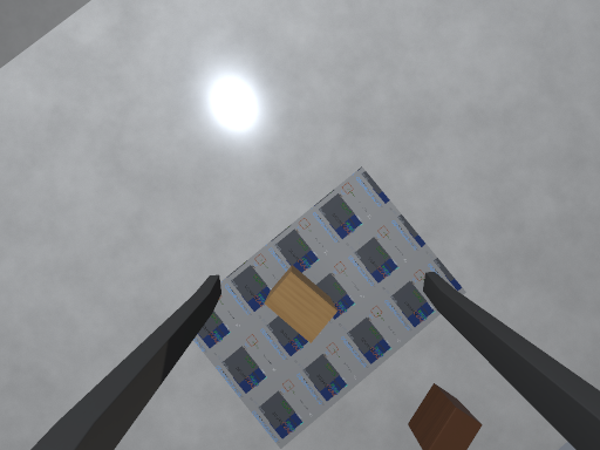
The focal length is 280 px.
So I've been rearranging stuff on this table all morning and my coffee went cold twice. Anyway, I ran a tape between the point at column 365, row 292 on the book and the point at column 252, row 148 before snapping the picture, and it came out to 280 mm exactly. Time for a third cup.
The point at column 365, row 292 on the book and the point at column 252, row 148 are 280 mm apart.
